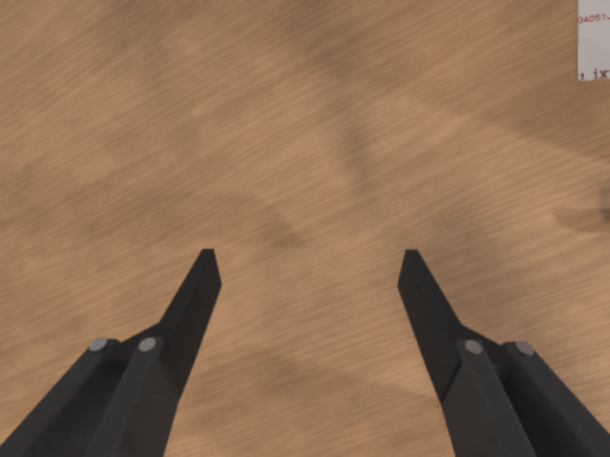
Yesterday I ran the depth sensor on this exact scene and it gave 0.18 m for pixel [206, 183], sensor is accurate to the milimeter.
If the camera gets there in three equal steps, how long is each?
0.06 m.
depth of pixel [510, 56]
Around 0.147 m.
